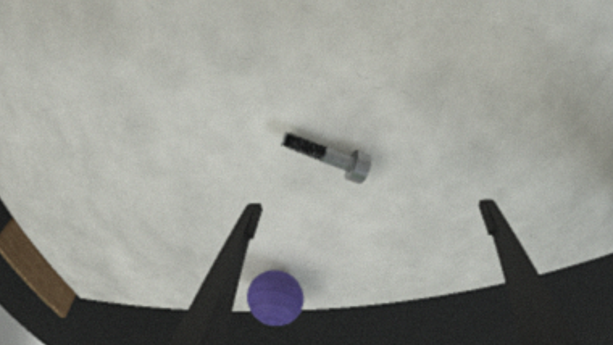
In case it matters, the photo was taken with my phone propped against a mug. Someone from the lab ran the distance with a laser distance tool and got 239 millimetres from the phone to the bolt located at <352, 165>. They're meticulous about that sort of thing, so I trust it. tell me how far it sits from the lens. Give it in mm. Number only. 239
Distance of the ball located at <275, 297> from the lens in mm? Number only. 304
